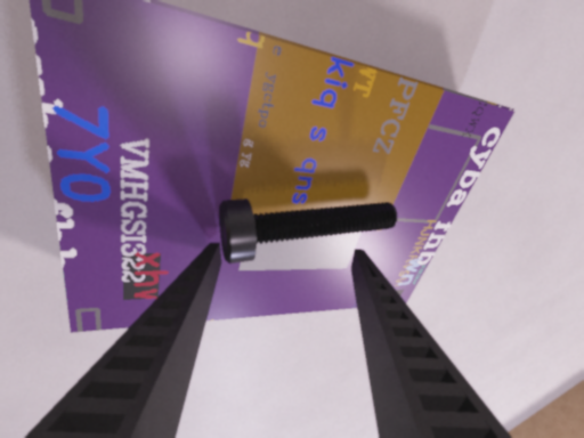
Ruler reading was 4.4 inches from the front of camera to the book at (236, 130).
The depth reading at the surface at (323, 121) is 4.8 inches.
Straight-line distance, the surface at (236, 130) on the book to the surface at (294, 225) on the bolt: 1.6 inches.
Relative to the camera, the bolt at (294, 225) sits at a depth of 4.8 inches.
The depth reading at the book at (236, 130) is 4.4 inches.
